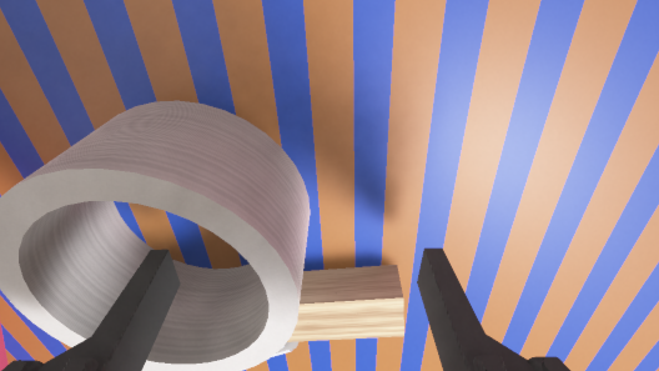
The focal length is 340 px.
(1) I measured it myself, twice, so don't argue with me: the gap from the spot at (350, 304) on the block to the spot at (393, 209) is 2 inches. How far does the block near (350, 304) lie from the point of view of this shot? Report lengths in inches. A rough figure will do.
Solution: Around 6 inches
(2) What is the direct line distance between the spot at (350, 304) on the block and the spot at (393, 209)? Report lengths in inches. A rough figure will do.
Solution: 2 inches
